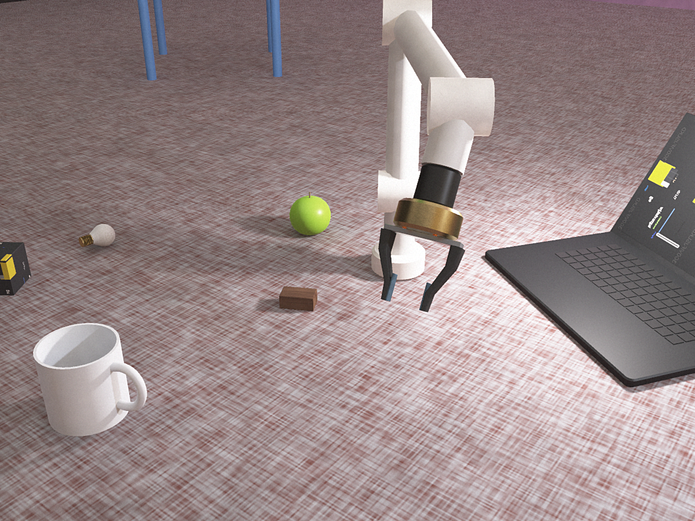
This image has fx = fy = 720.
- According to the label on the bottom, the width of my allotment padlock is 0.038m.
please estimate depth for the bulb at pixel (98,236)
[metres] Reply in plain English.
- The depth of the bulb at pixel (98,236) is 1.134m.
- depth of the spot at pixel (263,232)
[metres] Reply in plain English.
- The distance between the lens and the spot at pixel (263,232) is 1.207m.
